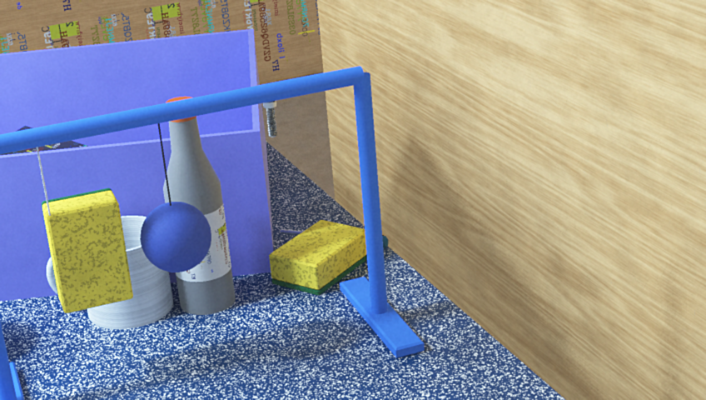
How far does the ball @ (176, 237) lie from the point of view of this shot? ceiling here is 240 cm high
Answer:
118.3 cm
